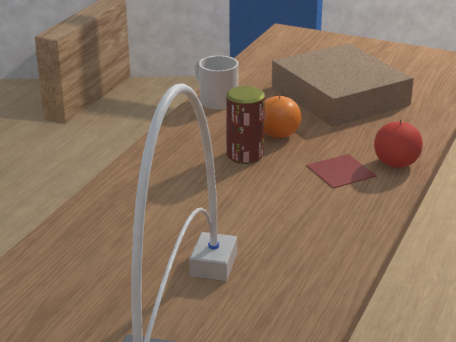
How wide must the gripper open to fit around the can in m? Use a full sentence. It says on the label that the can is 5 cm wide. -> Measured across, the can comes to 0.05 metres.
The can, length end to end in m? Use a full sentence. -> The true length of the can, not its pixel size, is 0.11 metres.
